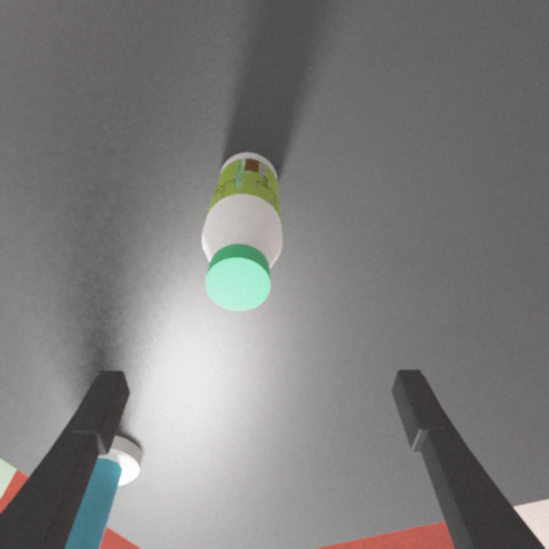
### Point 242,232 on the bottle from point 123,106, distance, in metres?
0.151

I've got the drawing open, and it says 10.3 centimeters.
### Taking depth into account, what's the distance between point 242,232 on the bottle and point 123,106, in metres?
0.103

